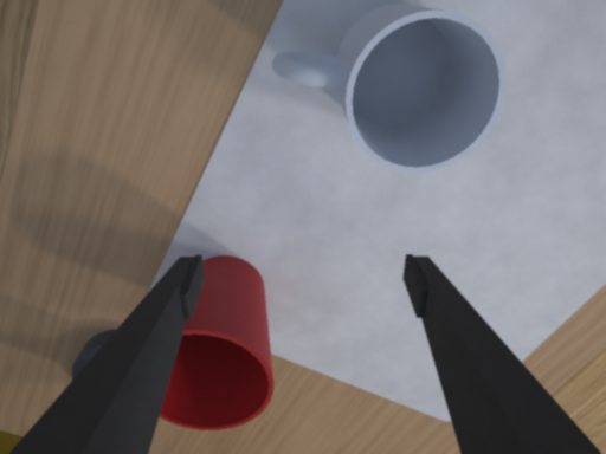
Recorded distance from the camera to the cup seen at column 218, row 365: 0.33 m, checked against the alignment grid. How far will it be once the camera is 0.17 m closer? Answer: 0.16 m
